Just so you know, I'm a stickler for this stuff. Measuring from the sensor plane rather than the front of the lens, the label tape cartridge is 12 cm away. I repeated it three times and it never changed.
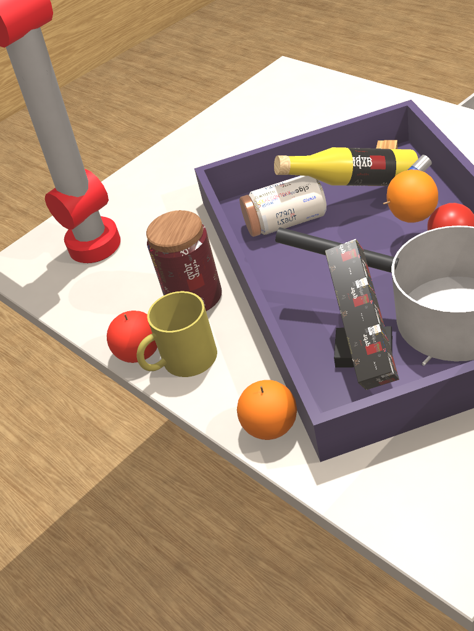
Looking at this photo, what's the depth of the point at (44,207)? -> approx. 297.5 cm
